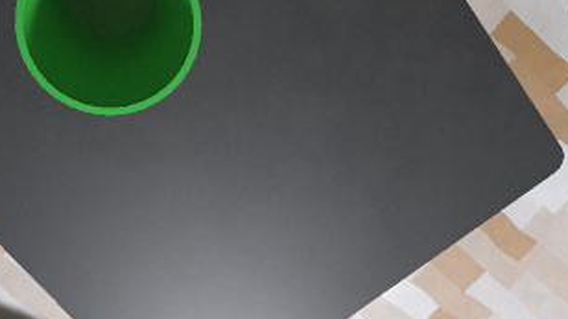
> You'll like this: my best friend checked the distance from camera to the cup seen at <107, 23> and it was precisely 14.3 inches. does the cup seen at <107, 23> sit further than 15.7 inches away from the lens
No
